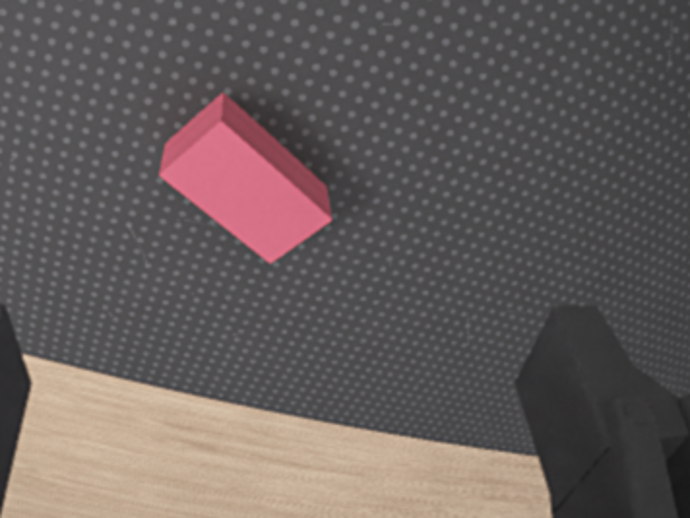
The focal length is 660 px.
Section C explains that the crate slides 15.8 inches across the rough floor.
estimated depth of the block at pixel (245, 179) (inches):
11.7
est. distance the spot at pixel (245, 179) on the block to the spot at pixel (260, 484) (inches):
67.2
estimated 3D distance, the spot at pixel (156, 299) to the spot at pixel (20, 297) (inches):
3.4
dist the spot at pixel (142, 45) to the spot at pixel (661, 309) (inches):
15.1
